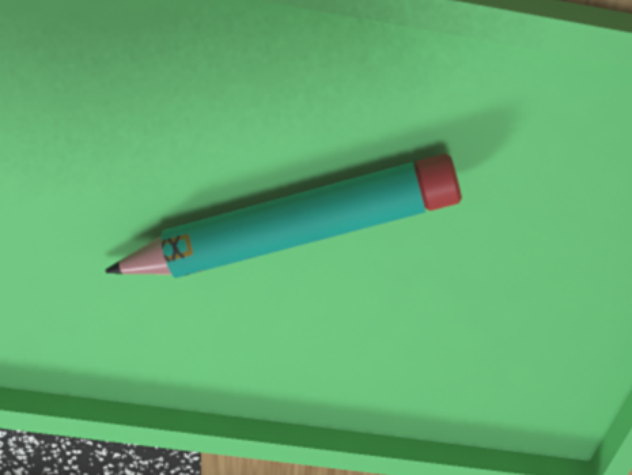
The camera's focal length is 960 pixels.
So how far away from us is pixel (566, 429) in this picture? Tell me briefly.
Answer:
Estimated at 29 centimeters.
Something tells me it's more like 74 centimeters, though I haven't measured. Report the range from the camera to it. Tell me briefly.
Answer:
Depth: 29 centimeters.
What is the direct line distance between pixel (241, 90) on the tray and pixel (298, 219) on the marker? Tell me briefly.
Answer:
My estimate is 3 centimeters.
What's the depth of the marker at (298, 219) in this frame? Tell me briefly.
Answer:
22 centimeters or so.
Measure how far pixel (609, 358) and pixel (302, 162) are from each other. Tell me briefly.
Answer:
roughly 11 centimeters
